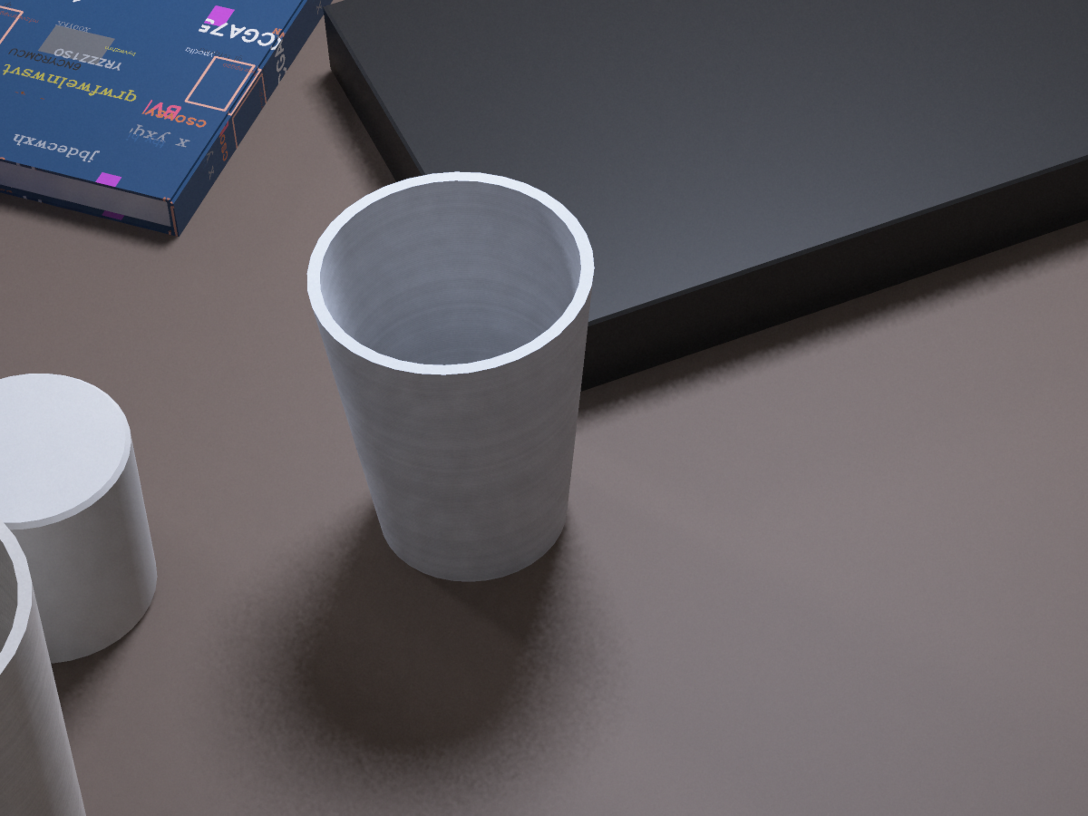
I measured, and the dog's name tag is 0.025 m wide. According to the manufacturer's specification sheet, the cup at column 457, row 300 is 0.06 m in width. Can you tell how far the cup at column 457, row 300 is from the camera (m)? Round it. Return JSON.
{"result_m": 0.9}

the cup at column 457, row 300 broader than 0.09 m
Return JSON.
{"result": false}

